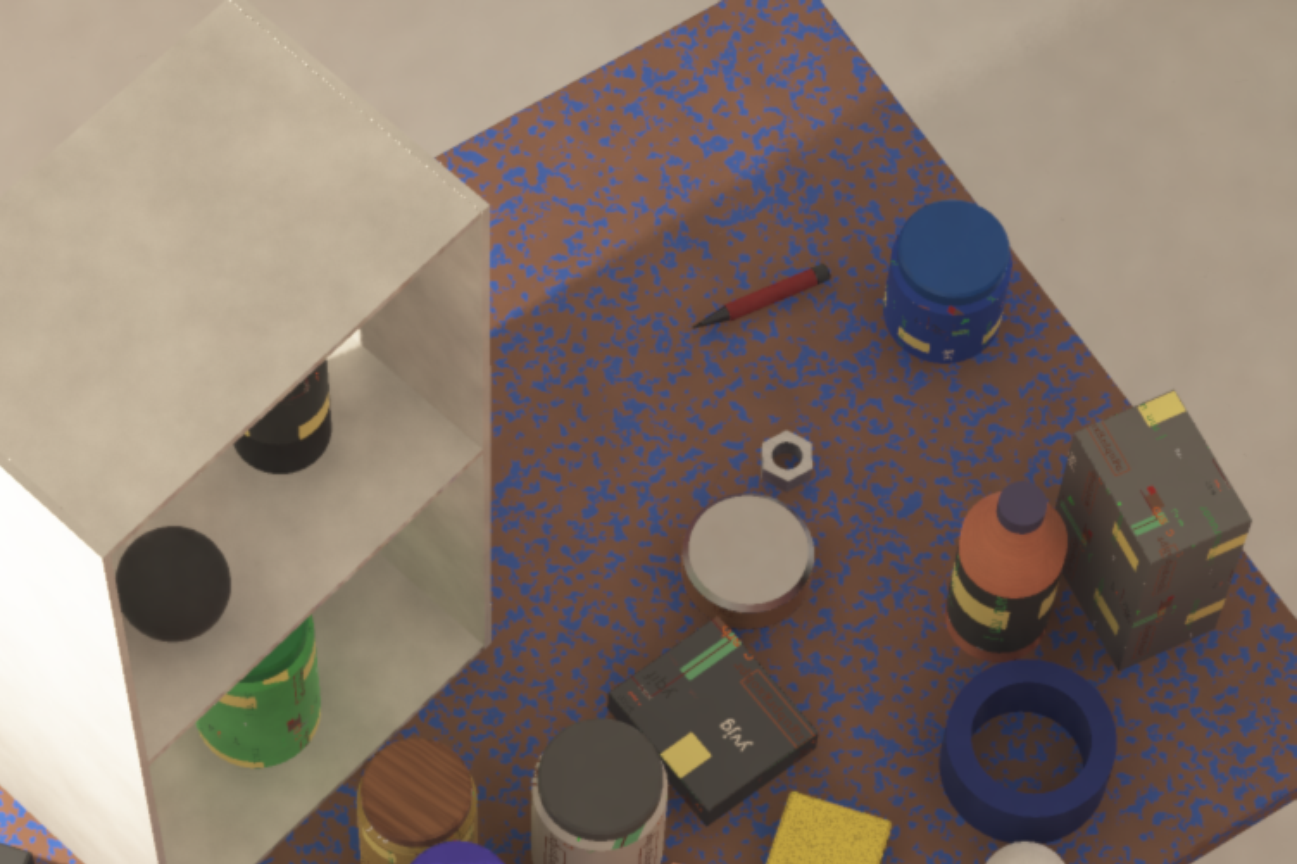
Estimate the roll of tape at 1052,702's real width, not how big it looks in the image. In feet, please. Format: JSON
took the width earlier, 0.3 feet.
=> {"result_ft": 0.3}
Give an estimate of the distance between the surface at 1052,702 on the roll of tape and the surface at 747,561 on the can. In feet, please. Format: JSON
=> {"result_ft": 0.6}
